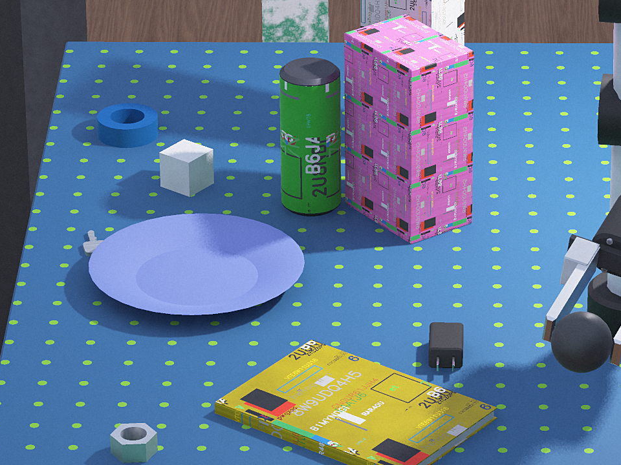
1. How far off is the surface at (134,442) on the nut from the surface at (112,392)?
I'd say 0.11 m.
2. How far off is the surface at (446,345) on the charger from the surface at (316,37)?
1.24 m or so.
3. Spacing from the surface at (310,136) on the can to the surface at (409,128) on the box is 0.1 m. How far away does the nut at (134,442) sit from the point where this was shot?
2.81 m.
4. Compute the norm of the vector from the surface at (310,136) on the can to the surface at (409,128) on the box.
The answer is 0.1 m.
